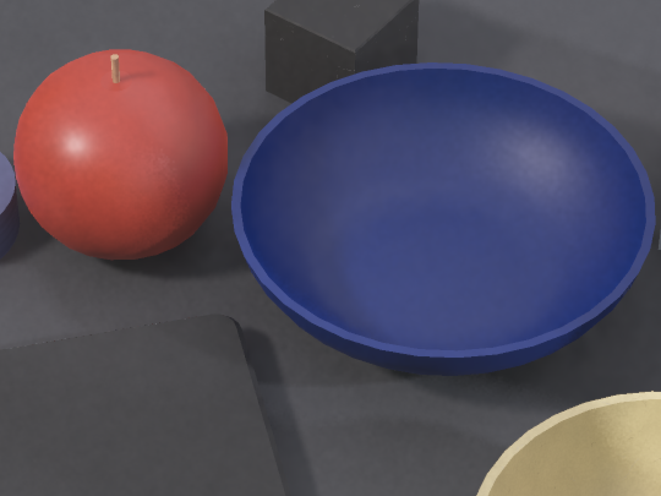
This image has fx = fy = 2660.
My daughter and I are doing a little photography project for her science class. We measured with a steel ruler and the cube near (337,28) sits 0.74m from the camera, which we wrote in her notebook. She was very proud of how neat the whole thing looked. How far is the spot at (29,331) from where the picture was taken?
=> 0.701m
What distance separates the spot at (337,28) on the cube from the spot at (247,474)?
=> 0.147m
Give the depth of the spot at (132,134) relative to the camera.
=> 0.684m
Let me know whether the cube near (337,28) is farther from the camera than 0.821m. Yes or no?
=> no
